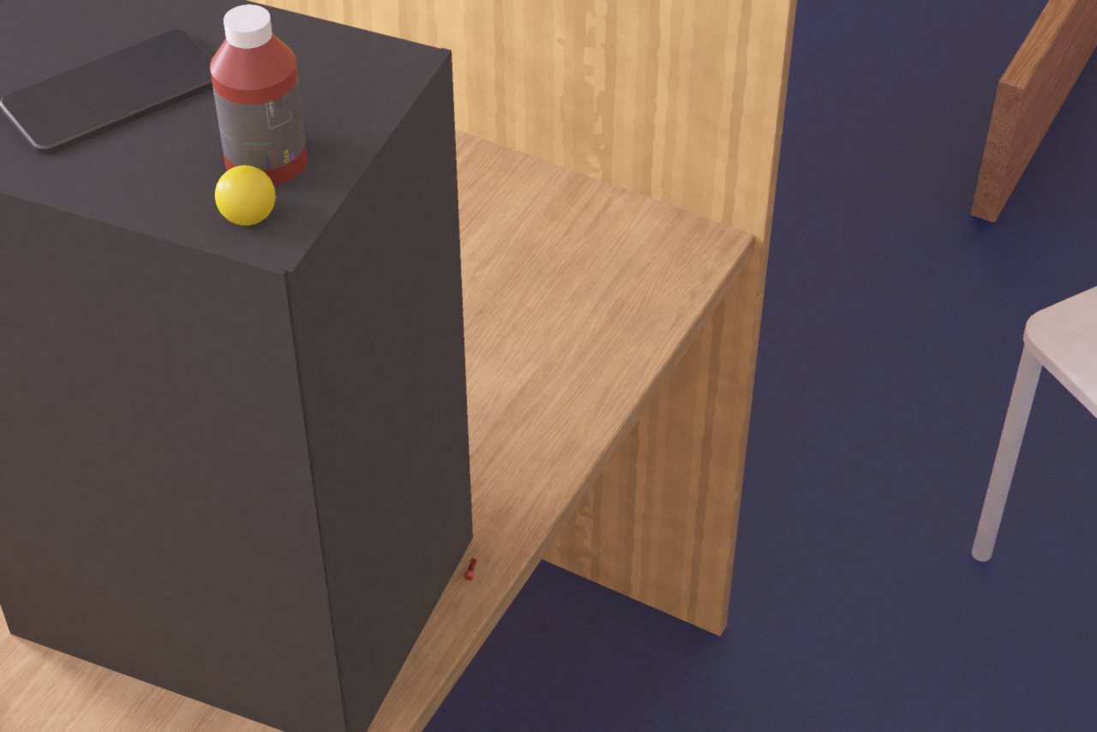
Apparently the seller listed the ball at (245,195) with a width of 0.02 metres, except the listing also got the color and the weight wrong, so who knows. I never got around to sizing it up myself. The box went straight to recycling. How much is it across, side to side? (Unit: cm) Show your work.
Depth ≈ 127.6 cm
Opposite edges: (215, 195), (274, 195)
Size in the image = 274 - 215 = 59 px
Focal length ≈ 1930 px
Physical size = depth × size in the image / focal length = 127.6 × 59 / 1930 = 3.9 cm
